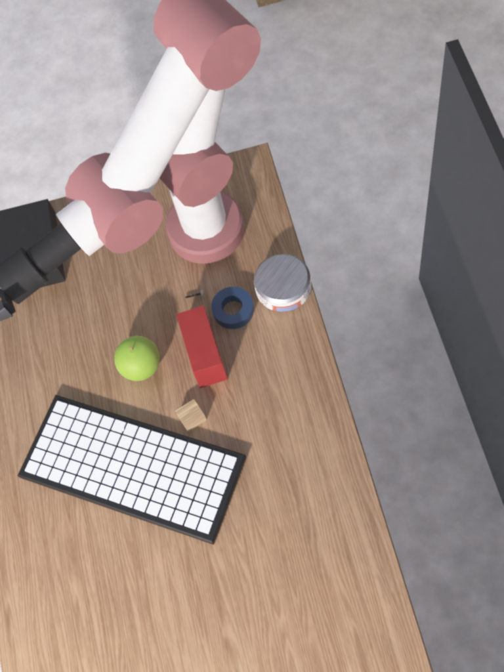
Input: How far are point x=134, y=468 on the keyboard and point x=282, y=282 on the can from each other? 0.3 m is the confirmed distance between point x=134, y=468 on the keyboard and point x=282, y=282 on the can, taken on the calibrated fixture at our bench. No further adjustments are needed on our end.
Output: 0.3 m.
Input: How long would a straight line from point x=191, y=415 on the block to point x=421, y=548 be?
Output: 0.66 m.
